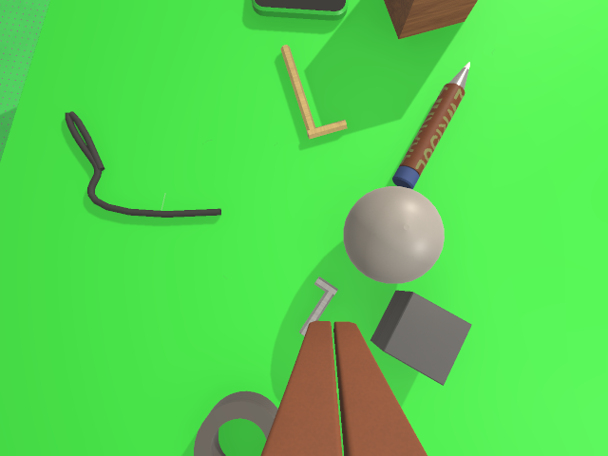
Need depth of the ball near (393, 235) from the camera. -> about 17.4 cm
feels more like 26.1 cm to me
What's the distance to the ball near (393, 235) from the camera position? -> about 17.4 cm
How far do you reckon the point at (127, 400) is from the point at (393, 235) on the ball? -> about 19 cm
